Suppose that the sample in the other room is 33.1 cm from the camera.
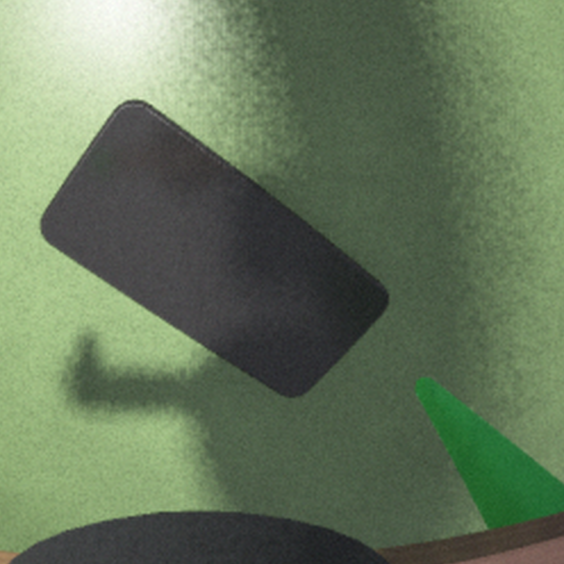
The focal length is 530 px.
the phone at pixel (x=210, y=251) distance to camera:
22.5 cm
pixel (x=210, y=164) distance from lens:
21 cm
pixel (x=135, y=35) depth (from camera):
19.1 cm
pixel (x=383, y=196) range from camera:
23.8 cm
